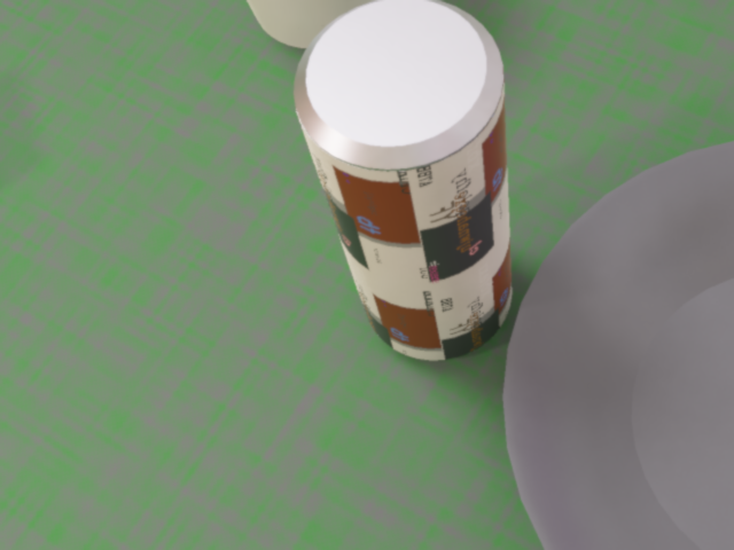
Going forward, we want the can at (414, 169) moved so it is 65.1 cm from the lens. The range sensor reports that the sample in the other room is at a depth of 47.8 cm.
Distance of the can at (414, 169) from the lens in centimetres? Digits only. 25.5
